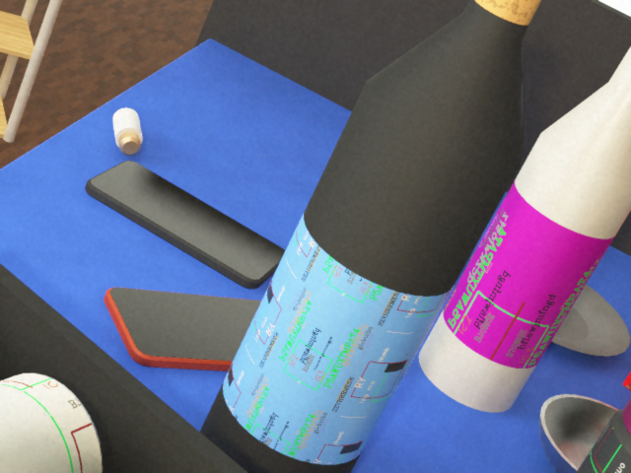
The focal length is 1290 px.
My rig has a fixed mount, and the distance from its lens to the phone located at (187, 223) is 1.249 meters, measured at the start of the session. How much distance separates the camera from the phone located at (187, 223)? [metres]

1.249 meters

